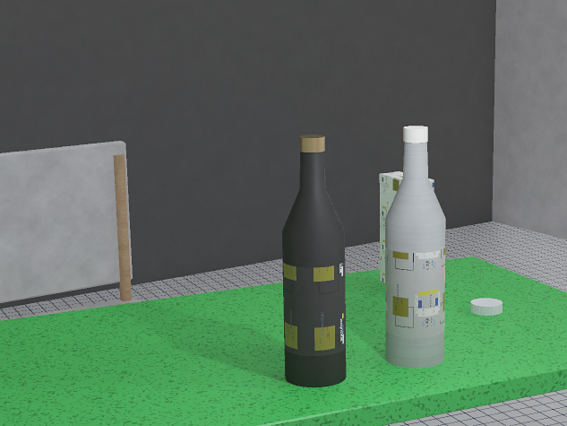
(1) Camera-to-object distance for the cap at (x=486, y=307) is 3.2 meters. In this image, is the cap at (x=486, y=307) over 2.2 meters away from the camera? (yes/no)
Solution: yes
